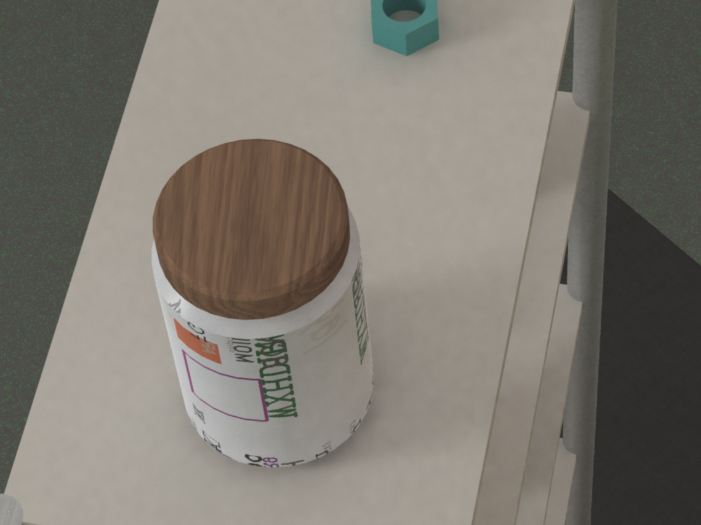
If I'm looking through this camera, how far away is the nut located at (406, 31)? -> 35.4 in.
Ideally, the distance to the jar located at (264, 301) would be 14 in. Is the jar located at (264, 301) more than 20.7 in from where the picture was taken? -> Yes.
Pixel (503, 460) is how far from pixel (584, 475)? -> 16.1 in.
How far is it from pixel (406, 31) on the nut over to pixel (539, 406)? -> 13.9 in.
